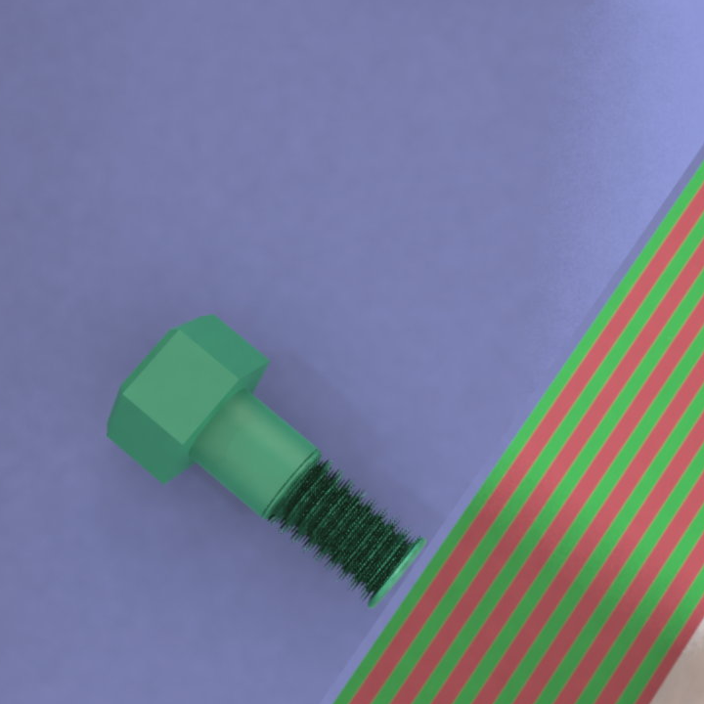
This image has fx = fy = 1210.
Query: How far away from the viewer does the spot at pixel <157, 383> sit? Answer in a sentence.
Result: The distance from the camera to the spot at pixel <157, 383> is 20.3 cm.
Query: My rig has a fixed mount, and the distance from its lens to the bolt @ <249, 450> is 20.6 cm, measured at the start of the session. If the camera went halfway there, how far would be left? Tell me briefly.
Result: It works out to 10.3 cm.
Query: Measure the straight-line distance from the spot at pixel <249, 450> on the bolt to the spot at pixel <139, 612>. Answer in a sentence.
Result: Between the spot at pixel <249, 450> on the bolt and the spot at pixel <139, 612>, the distance is 4 cm.
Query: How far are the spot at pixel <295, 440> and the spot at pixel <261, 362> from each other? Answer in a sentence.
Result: Measured point to point, the spot at pixel <295, 440> and the spot at pixel <261, 362> are 1.6 cm apart.
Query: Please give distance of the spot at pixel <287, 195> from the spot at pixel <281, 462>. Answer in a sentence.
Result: The vector from the spot at pixel <287, 195> to the spot at pixel <281, 462> has a length of 5.8 cm.
